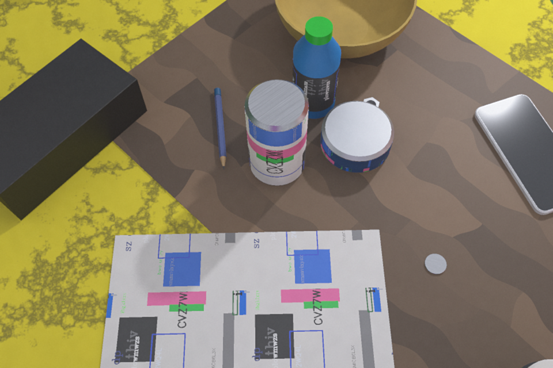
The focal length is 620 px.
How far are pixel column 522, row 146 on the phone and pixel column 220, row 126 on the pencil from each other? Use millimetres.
365 mm
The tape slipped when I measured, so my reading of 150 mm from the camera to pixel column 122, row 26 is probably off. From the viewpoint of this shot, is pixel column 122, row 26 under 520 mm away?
no
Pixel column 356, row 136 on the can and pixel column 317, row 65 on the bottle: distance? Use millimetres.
95 mm
